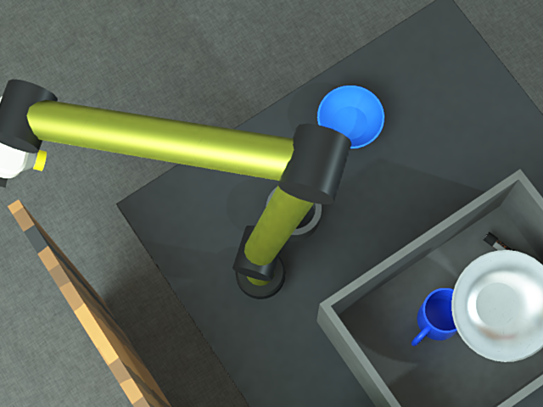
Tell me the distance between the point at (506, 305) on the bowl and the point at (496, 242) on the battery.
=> 14 cm
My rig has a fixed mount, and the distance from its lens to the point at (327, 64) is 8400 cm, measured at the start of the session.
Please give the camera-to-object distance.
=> I think there's been a mix-up: it looks like 278 cm, not 8400 cm.
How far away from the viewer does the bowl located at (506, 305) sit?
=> 191 cm
